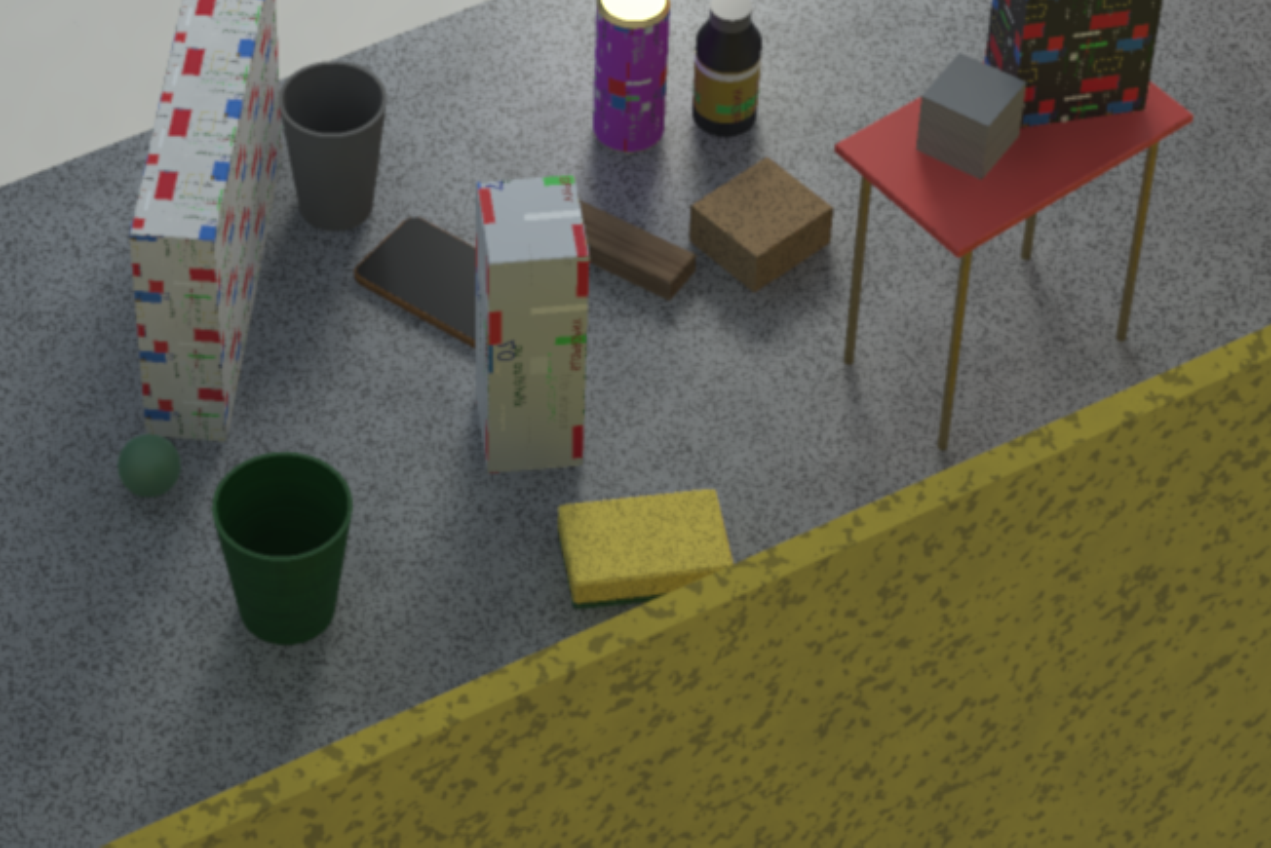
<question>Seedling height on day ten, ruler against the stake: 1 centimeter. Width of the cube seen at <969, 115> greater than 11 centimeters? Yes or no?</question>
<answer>no</answer>
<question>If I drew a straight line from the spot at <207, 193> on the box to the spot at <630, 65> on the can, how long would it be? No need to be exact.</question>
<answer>roughly 39 centimeters</answer>
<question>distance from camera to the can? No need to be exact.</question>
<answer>roughly 290 centimeters</answer>
